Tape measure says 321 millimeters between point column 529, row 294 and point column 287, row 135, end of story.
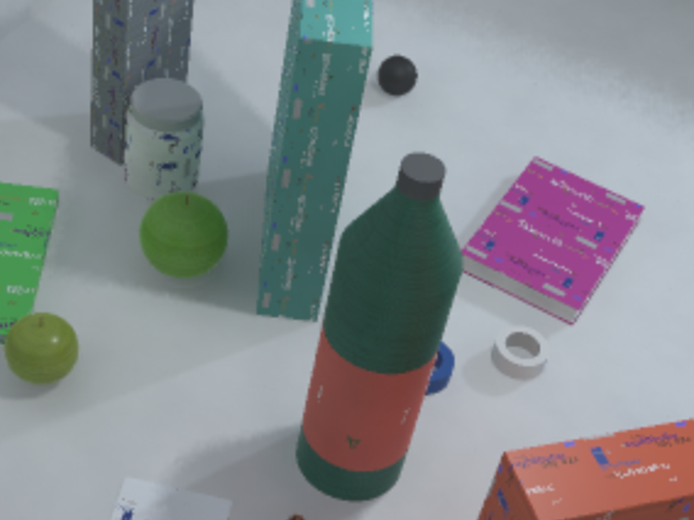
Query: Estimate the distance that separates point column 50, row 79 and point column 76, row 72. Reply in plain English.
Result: 31 millimeters
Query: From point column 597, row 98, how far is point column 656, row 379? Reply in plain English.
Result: I get 414 millimeters.
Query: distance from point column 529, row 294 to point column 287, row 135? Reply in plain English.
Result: The answer is 321 millimeters.
